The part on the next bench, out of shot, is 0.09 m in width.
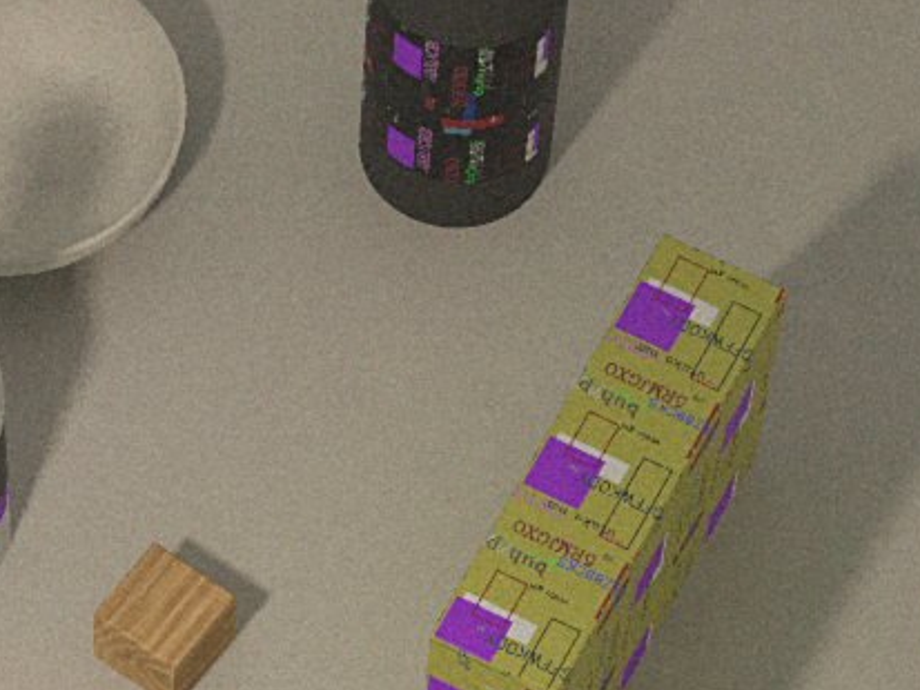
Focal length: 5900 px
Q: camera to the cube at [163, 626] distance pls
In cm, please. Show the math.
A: True span ≈ 5.4 cm
Edges: (114, 591), (215, 660)
Span in pixels = √((215 - 114)² + (660 - 591)²) = 122 px
Distance from the camera = focal length × true span / span in pixels = 5900 × 5.4 / 122 = 261.1 cm
